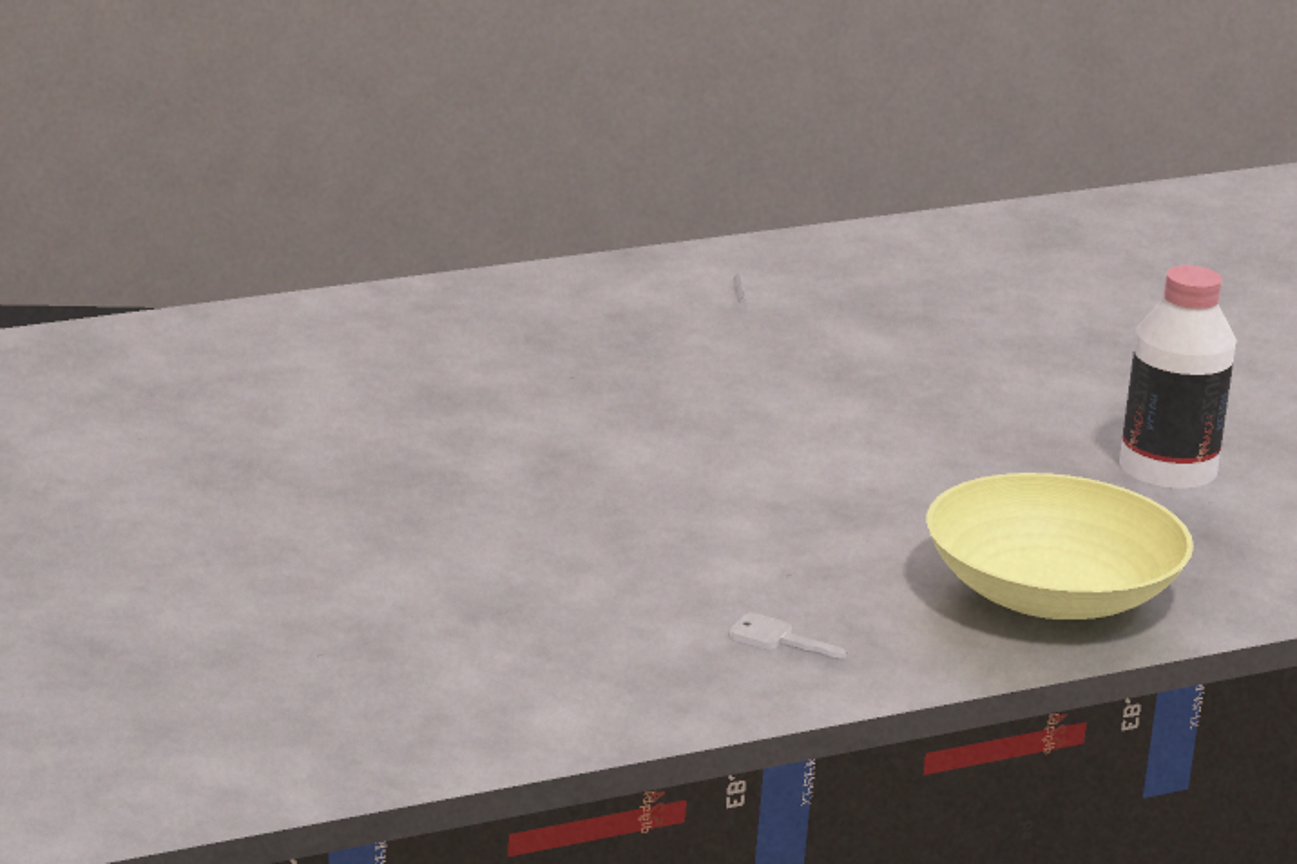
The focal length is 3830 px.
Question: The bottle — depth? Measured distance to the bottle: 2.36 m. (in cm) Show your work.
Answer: Distance from the camera = 236.0 cm (as stated)
Answer: 236.0 cm
